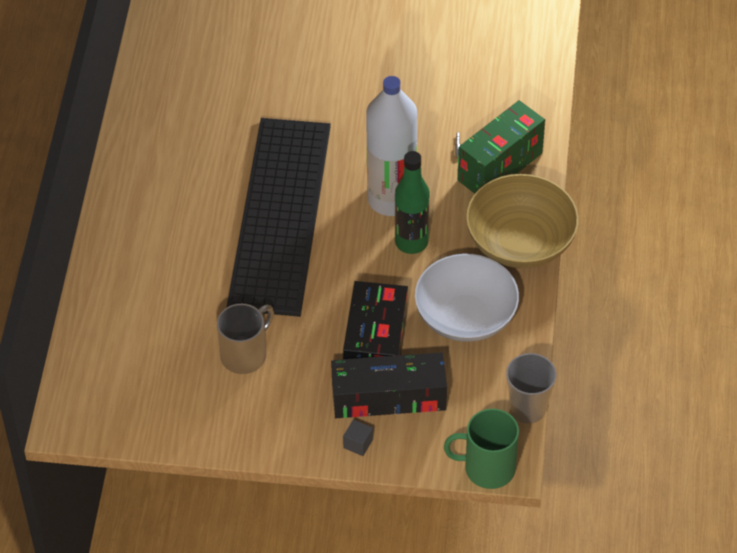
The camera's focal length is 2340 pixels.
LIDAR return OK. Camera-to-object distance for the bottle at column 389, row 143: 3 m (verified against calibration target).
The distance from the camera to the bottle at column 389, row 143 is 3 m.
